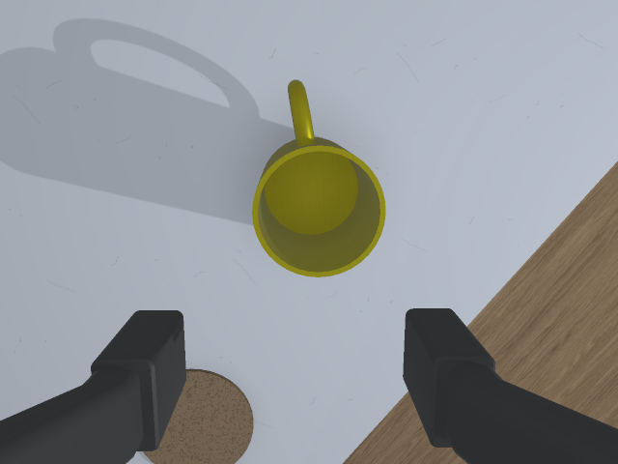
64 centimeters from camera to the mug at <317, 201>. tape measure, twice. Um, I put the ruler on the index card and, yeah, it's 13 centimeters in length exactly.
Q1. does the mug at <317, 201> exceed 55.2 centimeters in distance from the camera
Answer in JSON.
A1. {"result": true}

